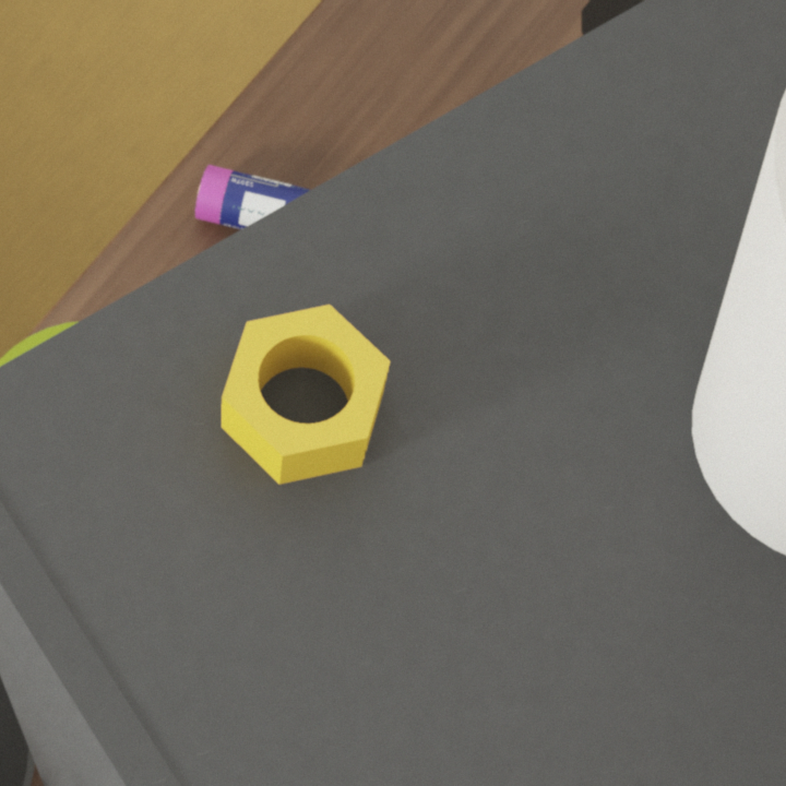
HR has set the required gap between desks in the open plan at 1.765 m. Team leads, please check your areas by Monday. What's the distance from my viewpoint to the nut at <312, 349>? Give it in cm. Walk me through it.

Actual size ≈ 3.2 cm
Edges: (230, 372), (375, 415)
Size in pixels = √((375 − 230)² + (415 − 372)²) = 151 px
Focal length ≈ 1850 px
Distance from the camera = focal length × actual size ÷ size in pixels = 1850 × 3.2 ÷ 151 = 39.2 cm
